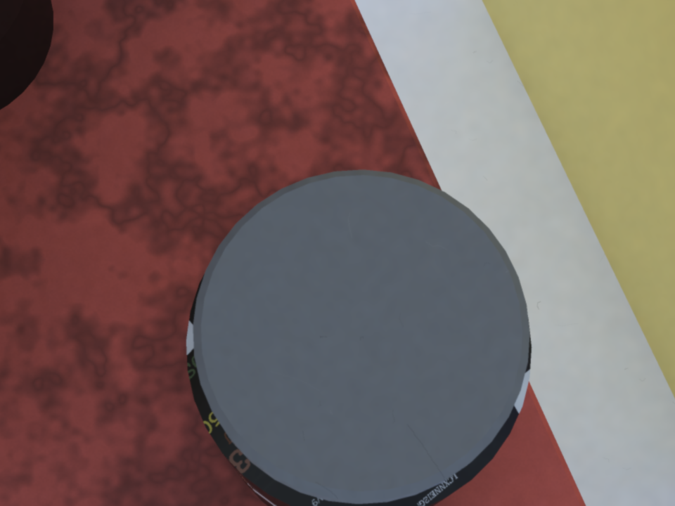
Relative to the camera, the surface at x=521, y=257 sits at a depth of 1324mm.
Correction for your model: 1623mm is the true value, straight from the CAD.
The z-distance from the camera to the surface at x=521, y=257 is 1623mm.
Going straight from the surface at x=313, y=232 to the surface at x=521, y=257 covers 1287mm.
